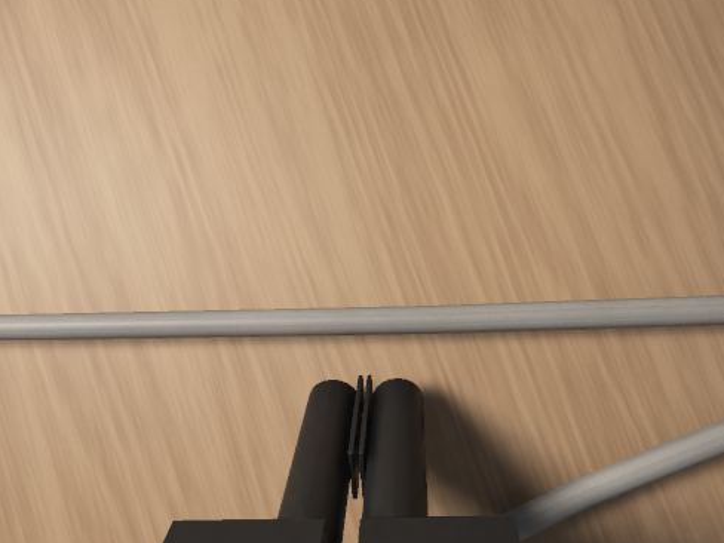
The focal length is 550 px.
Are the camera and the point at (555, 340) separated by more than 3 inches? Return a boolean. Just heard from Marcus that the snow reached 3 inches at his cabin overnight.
true
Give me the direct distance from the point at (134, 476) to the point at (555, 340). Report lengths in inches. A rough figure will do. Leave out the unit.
4
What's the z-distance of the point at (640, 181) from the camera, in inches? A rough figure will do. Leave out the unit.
4
